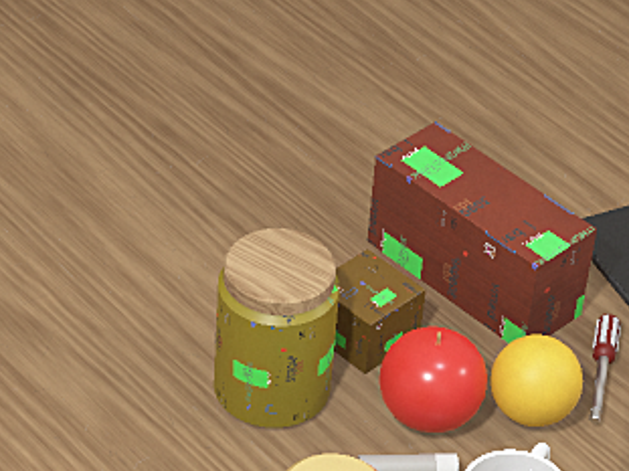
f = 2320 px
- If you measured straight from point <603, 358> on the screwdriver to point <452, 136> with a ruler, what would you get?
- 0.21 m
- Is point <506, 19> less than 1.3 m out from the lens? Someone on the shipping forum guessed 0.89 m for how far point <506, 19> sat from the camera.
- No
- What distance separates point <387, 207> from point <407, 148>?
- 0.05 m
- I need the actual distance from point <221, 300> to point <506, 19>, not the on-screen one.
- 0.56 m
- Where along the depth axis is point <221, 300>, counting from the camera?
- 1.62 m
